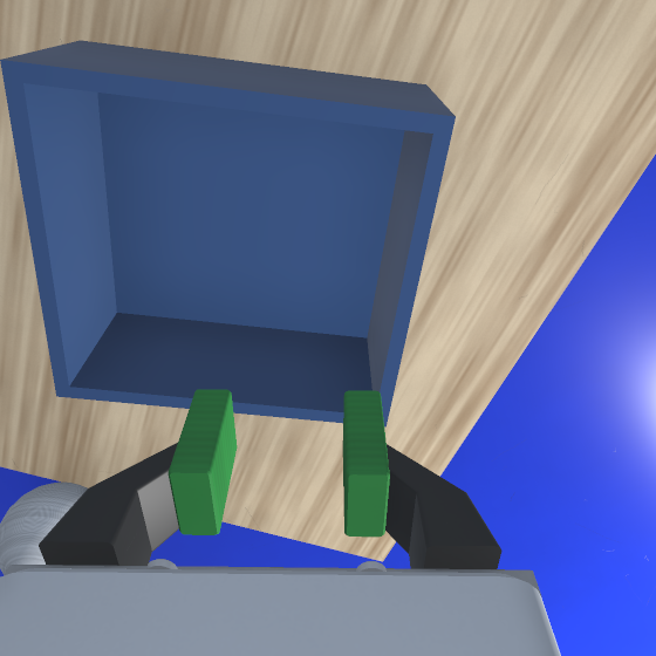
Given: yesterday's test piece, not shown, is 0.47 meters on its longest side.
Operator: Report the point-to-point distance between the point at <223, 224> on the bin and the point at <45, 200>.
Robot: 0.09 meters.
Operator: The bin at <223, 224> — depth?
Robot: 0.29 meters.
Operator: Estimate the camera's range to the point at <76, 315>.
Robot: 0.26 meters.
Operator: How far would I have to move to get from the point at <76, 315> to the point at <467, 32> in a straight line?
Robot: 0.21 meters.
